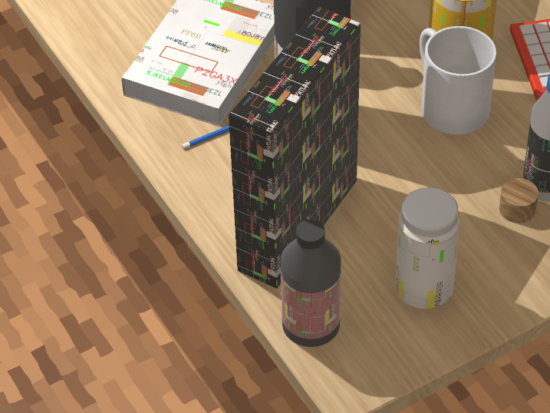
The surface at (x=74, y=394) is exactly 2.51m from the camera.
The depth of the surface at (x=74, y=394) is 2.51m.
